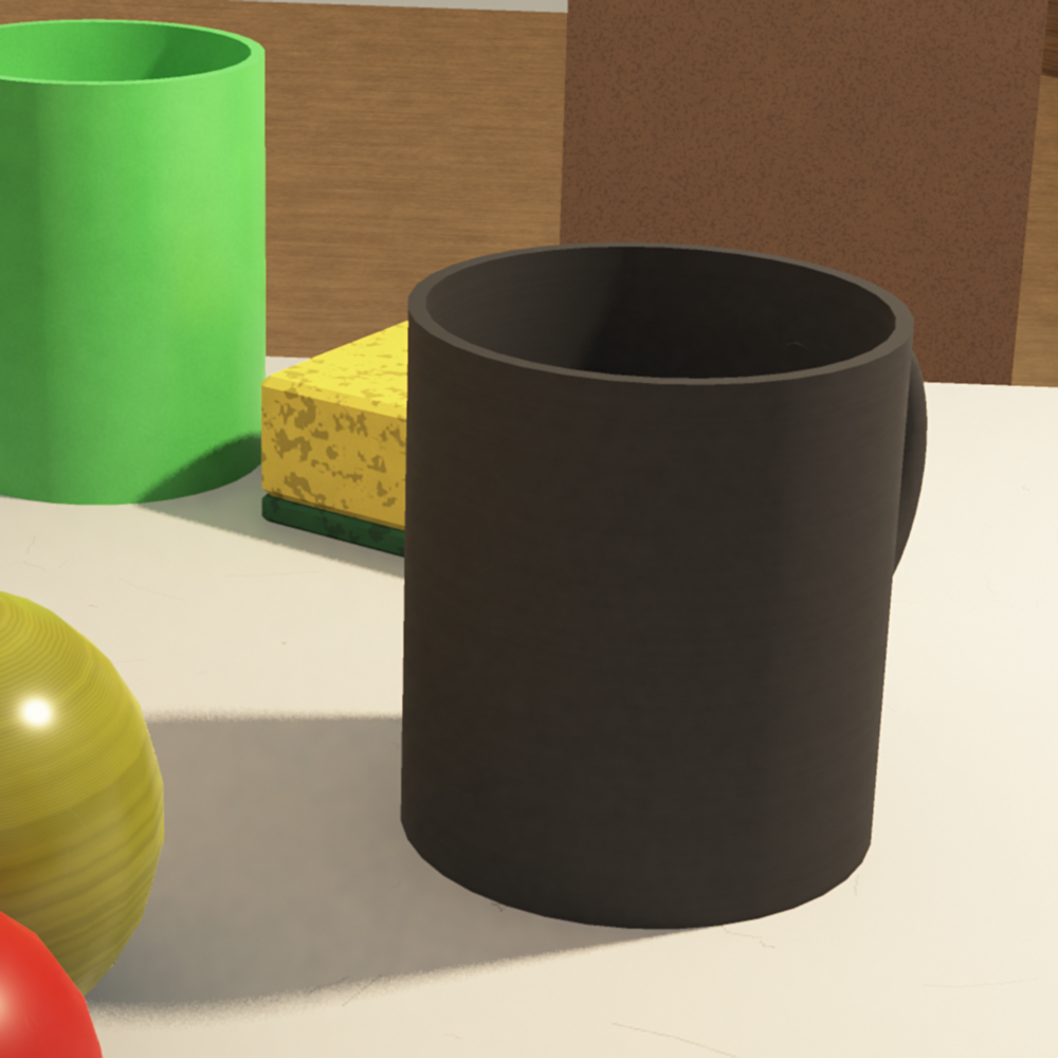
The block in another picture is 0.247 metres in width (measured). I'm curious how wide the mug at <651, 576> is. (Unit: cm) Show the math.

Distance: about 46.2 cm
Endpoints: (404, 582), (891, 589)
Apparent size = sqrt((891 - 404)^2 + (589 - 582)^2) = 487 px
Focal length: about 2740 px
Physical size = distance * apparent size / focal length = 46.2 * 487 / 2740 = 8.2 cm
